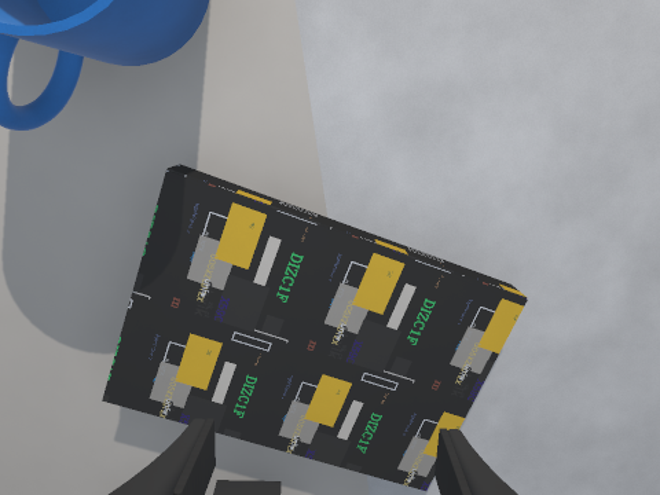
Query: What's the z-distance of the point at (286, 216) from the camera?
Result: Depth: 0.226 meters.
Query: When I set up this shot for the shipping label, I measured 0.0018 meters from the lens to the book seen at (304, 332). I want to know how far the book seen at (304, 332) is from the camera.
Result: About 0.244 meters, going by the photo. Is 0.0018 meters a typo?
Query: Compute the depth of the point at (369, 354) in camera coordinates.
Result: It's 0.249 meters away.
